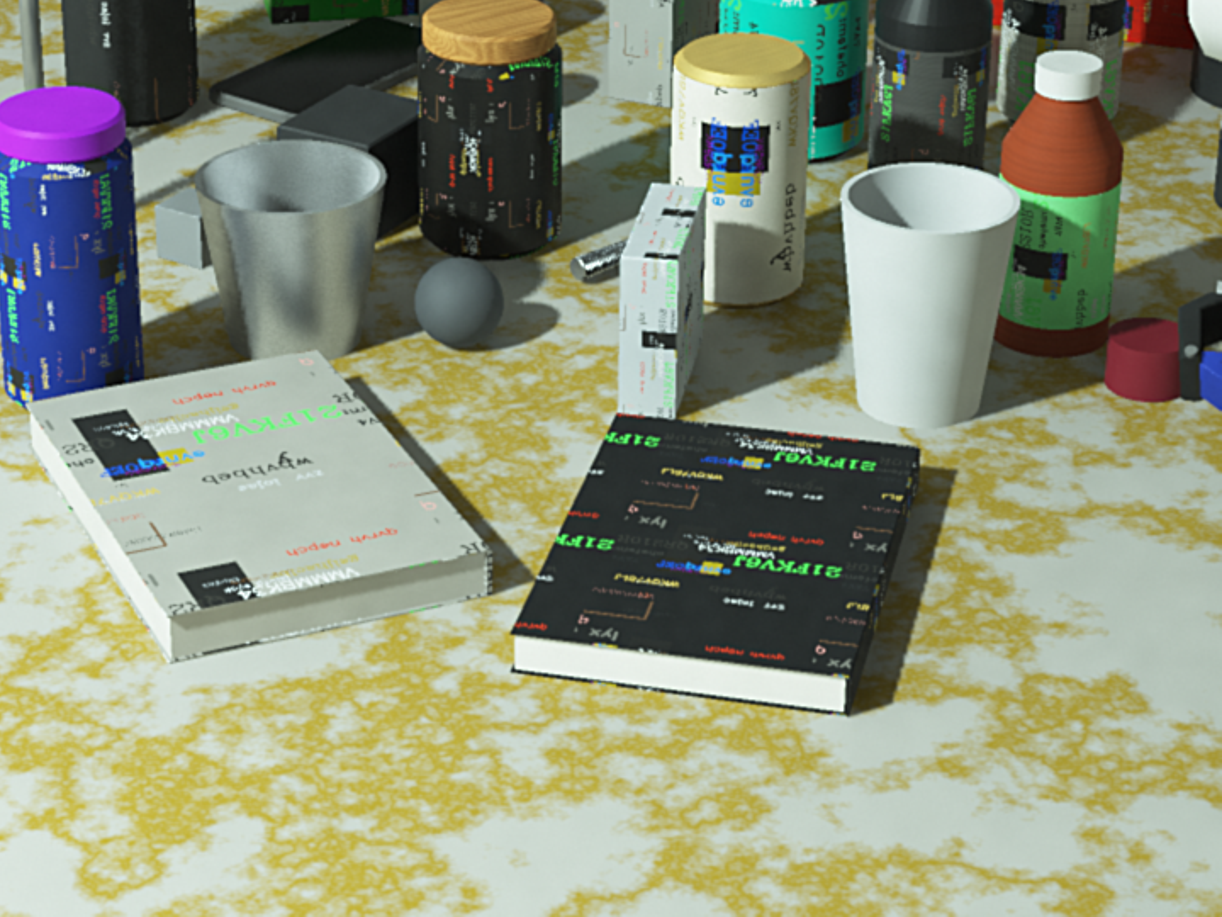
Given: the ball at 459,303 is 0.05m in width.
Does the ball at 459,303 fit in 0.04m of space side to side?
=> No.
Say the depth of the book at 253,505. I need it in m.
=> 1.78
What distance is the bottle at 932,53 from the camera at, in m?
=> 2.13
